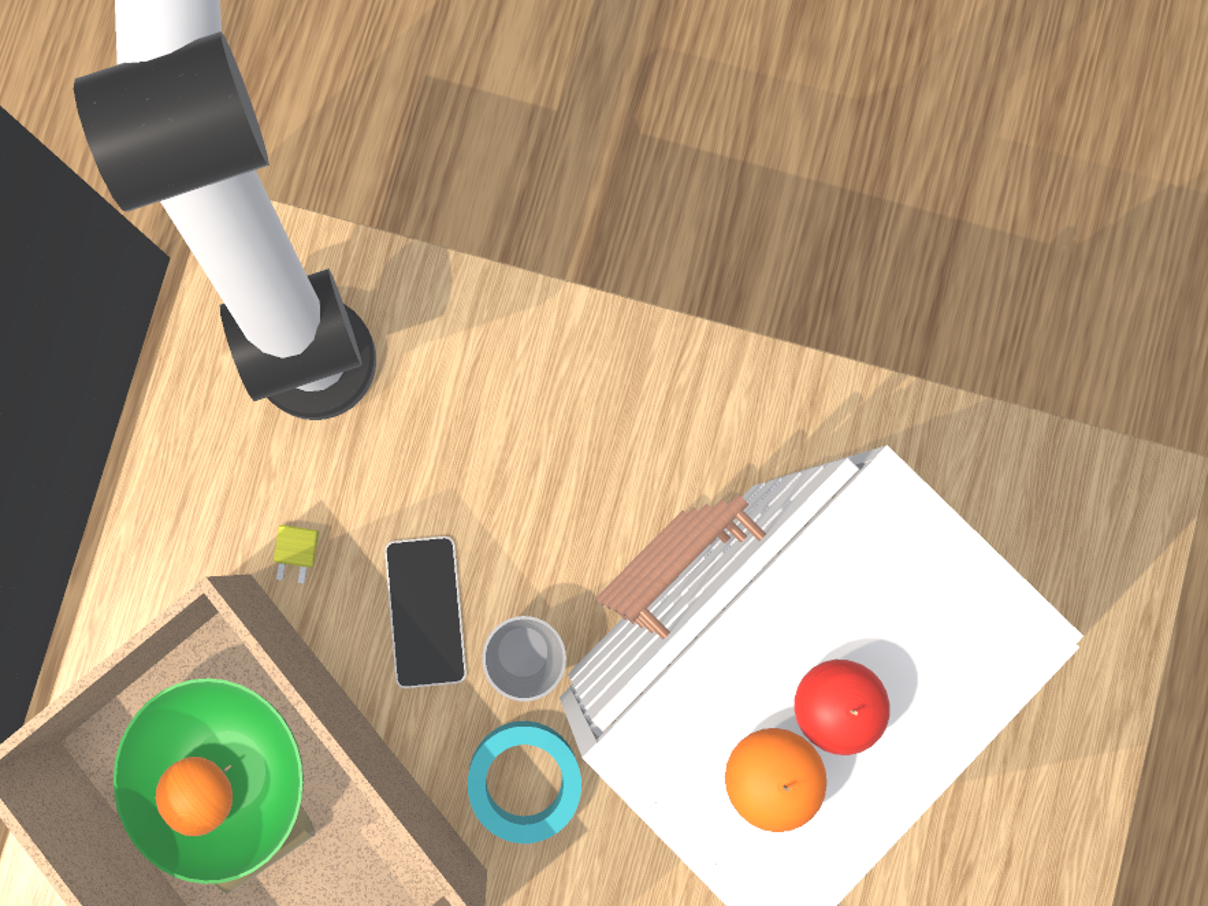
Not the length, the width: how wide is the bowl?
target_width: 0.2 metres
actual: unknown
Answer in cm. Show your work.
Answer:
Depth ≈ 134.6 cm
Edges: (114, 781), (303, 781)
Size in pixels = 303 - 114 = 189 px
Focal length ≈ 1420 px
Actual size = depth * size in pixels / focal length = 134.6 * 189 / 1420 = 17.9 cm
